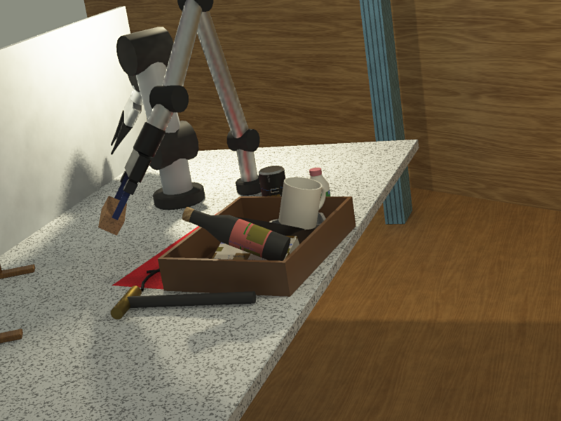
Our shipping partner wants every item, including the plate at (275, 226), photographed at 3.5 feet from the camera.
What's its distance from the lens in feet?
Roughly 6.9 feet
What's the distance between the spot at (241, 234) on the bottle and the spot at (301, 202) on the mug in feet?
Roughly 0.6 feet
